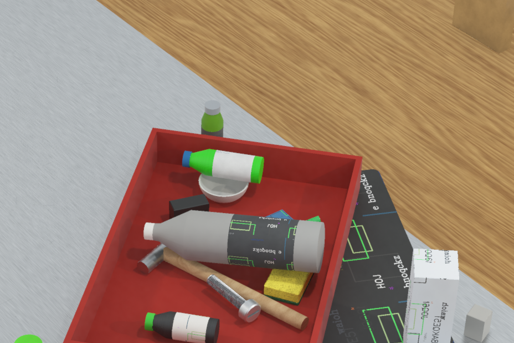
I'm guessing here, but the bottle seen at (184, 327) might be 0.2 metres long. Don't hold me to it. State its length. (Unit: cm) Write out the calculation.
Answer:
Depth ~ 268.8 cm
Endpoints: (145, 320), (218, 332)
Span in pixels = sqrt((218 - 145)**2 + (332 - 320)**2) = 74 px
Focal length ~ 1610 px
Physical span = depth * span in pixels / focal length = 268.8 * 74 / 1610 = 12.4 cm
